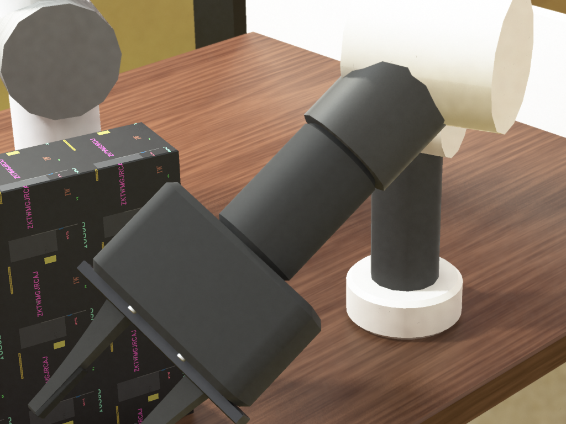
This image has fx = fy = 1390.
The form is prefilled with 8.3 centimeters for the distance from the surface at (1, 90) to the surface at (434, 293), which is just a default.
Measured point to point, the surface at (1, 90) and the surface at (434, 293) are 246.8 centimeters apart.
